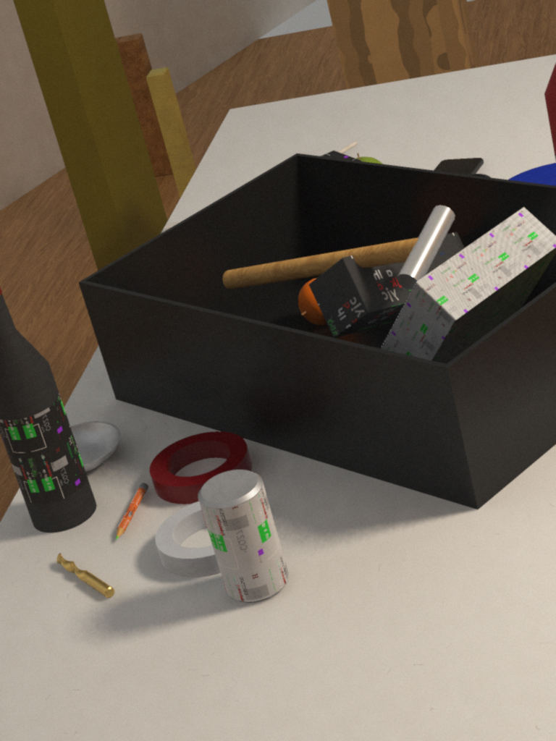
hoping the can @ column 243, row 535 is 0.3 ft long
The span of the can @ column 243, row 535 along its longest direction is 0.4 ft.
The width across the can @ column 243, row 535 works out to 0.2 ft.
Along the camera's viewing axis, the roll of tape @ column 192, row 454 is 6.5 ft out.
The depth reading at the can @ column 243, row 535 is 5.4 ft.
